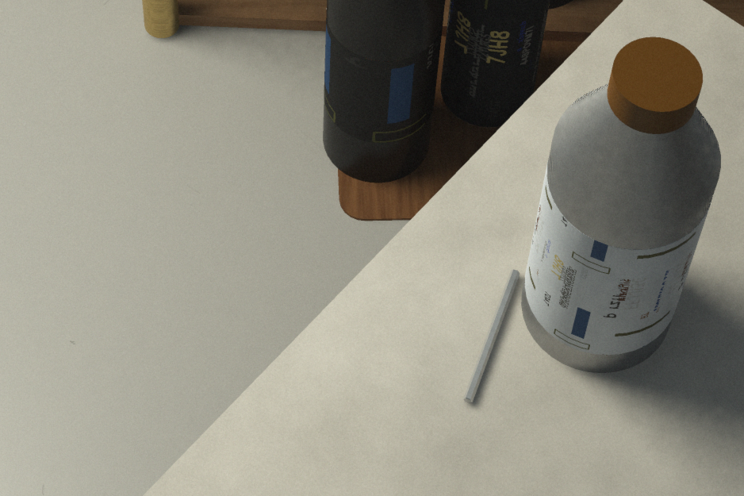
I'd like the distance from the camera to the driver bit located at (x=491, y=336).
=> 78.6 centimeters.
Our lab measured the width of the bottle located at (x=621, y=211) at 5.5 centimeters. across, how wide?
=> 5.5 centimeters.
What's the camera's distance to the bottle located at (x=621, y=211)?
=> 66.4 centimeters.
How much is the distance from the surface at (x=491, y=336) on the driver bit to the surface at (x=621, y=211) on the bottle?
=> 11 centimeters.
